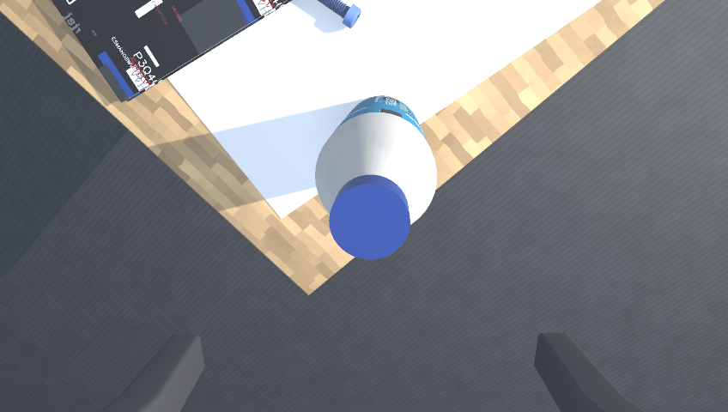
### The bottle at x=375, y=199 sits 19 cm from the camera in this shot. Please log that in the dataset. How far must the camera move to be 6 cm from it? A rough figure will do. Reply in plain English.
It works out to 13 cm.

